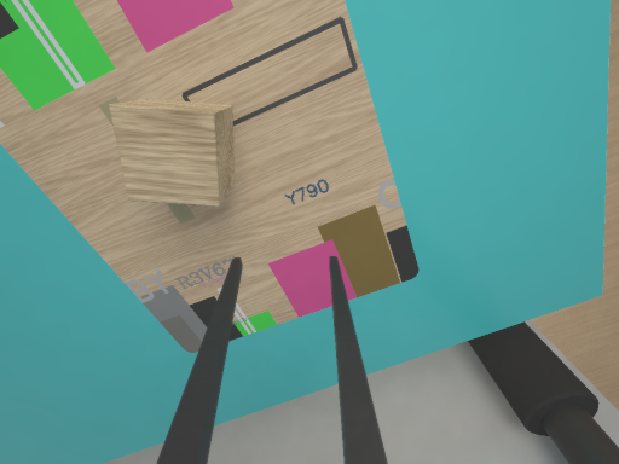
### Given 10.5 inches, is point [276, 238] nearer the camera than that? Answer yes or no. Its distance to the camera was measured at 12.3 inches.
No

